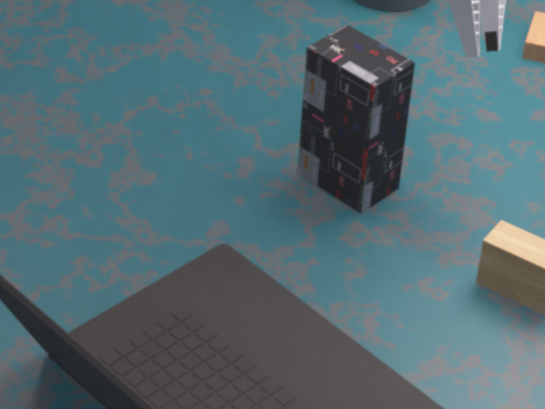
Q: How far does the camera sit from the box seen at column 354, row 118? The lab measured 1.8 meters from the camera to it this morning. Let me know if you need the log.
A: It's 1.8 meters away.
